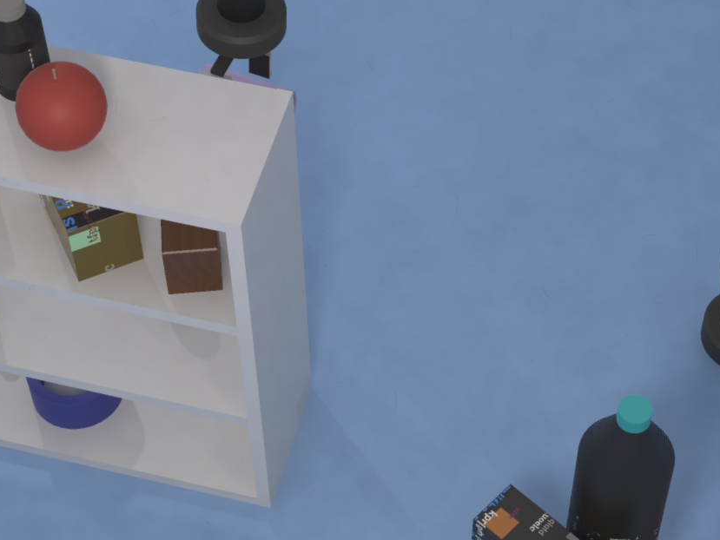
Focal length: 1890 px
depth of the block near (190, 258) 1.67 m.
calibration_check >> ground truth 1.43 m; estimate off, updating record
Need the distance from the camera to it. 1.43 m.
